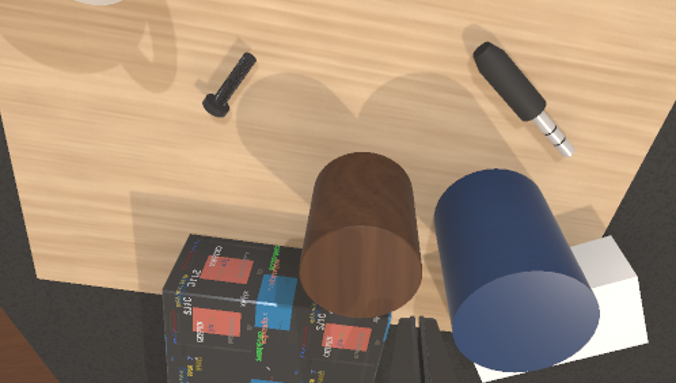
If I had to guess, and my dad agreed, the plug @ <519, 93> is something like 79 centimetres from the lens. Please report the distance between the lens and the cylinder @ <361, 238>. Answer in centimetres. ~19.3 centimeters.
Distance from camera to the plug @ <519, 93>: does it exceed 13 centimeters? Yes.
